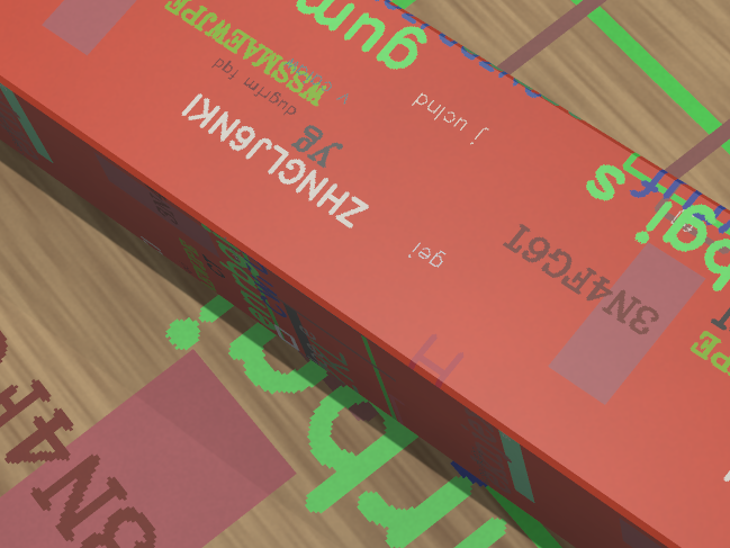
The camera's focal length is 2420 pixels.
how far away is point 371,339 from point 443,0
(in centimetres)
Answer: 8.2cm
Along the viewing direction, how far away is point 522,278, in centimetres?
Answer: 34cm
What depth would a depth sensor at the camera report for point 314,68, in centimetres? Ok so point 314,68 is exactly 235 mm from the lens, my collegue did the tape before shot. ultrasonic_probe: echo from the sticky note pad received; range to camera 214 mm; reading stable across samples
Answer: 23.5cm
